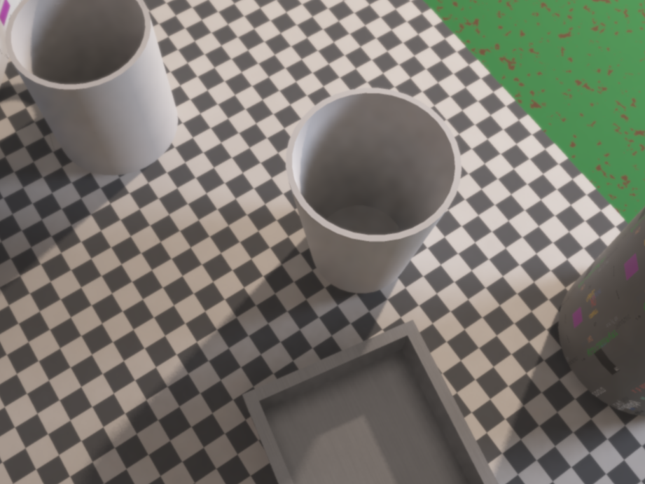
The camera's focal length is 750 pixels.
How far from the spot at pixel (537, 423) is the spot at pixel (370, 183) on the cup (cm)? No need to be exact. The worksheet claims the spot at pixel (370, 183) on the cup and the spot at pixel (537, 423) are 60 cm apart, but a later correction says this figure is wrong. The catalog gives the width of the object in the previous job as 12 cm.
16 cm.
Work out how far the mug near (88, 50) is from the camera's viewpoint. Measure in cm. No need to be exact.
46 cm.
